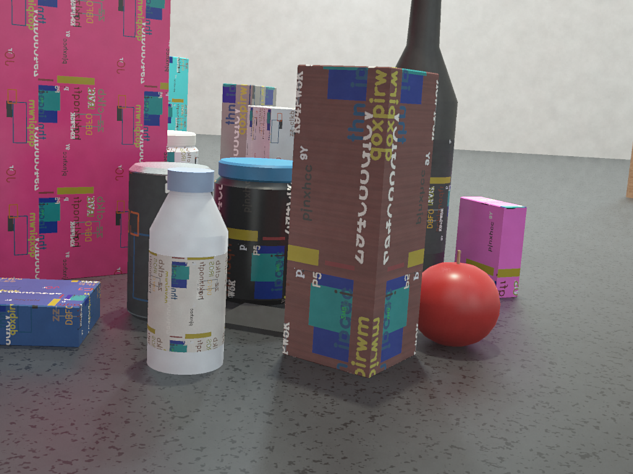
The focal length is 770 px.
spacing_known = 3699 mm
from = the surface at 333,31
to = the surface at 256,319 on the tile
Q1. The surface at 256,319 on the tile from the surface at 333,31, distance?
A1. 3699 mm

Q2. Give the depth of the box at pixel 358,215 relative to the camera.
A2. about 617 mm

